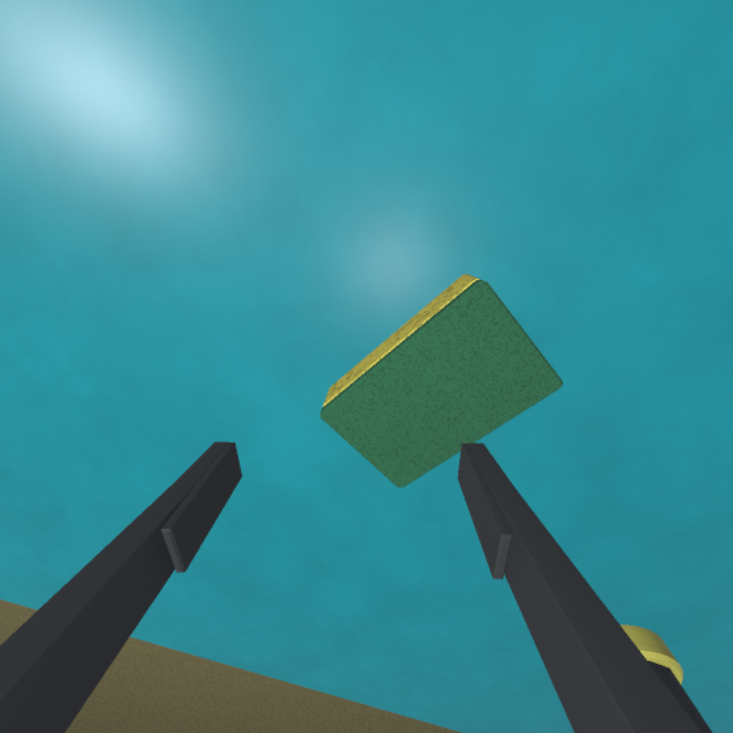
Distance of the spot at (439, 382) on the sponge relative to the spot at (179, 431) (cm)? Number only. 17.2
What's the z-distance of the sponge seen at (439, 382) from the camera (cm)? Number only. 14
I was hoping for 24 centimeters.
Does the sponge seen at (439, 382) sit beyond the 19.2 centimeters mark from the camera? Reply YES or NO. NO
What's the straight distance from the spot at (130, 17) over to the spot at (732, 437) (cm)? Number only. 36.5
